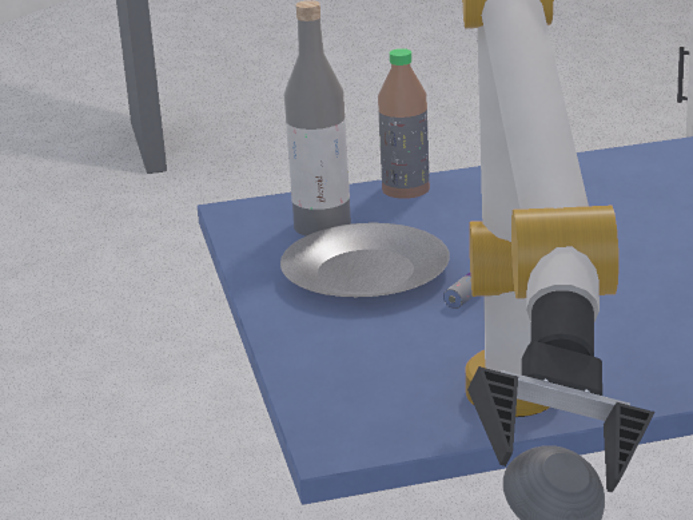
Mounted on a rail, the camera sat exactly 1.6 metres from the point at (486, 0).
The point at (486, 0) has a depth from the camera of 1.6 metres.
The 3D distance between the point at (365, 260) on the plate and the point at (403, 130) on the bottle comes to 0.23 metres.
